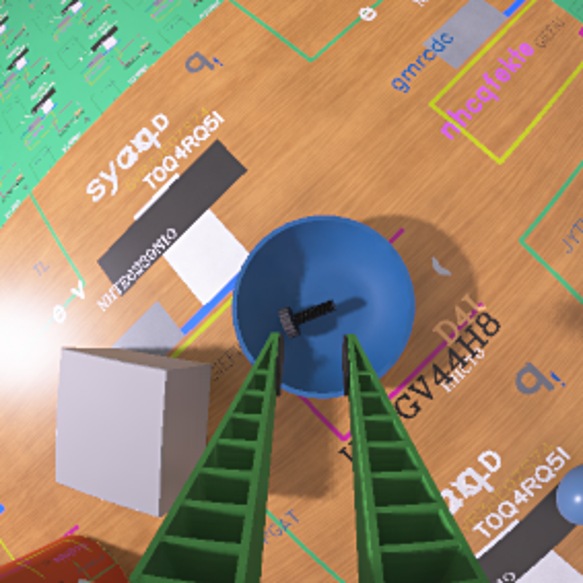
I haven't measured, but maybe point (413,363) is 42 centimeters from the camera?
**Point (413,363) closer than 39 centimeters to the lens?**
yes

